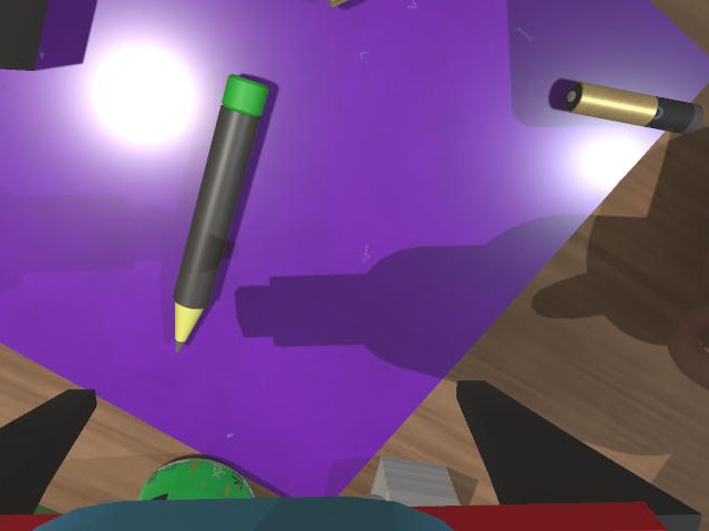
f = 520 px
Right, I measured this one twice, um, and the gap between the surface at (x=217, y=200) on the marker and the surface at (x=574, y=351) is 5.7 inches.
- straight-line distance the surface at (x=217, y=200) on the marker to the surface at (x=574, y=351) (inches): 5.7
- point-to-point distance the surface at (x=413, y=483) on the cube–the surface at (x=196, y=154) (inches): 5.8
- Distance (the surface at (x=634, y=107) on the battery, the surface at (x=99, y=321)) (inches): 7.6
